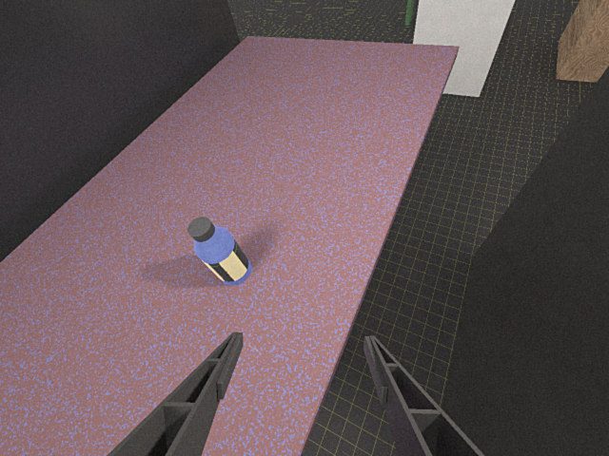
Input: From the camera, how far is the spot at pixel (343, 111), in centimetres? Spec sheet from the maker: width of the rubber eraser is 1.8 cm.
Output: 63.9cm
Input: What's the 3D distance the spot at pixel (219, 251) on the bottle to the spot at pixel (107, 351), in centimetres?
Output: 23.8cm
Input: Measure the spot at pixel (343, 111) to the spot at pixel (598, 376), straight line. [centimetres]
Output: 61.3cm
